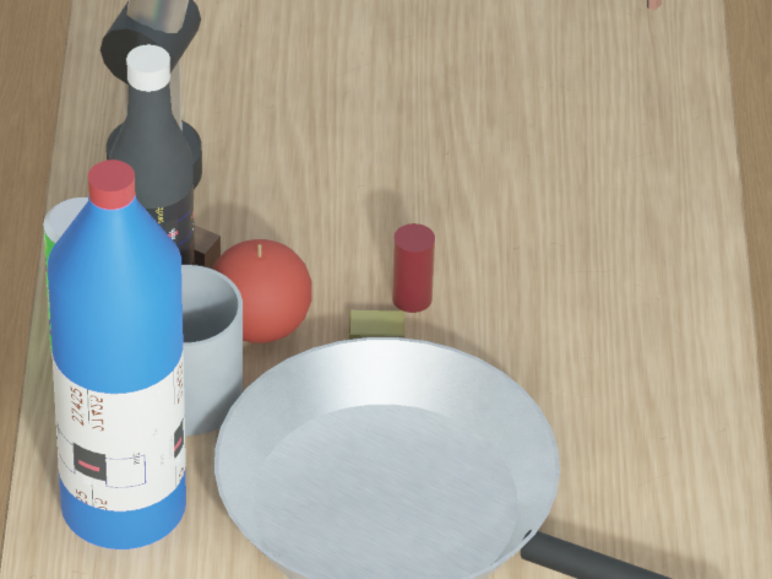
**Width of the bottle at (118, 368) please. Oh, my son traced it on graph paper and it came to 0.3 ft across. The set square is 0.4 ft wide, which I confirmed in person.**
0.3 ft

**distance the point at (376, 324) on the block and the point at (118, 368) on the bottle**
1.1 ft

